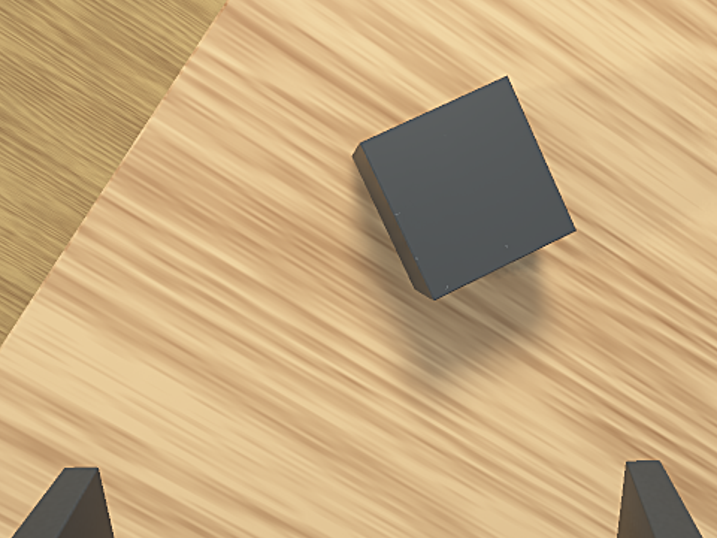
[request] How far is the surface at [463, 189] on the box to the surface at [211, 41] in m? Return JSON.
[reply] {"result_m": 0.162}
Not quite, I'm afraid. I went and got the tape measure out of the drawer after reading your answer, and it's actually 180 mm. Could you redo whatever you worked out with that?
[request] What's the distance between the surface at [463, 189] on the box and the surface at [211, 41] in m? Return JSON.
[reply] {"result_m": 0.18}
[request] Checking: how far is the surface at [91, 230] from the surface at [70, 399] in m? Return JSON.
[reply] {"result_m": 0.099}
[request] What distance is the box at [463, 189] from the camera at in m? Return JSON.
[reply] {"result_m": 0.393}
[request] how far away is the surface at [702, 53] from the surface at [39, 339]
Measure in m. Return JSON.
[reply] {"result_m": 0.445}
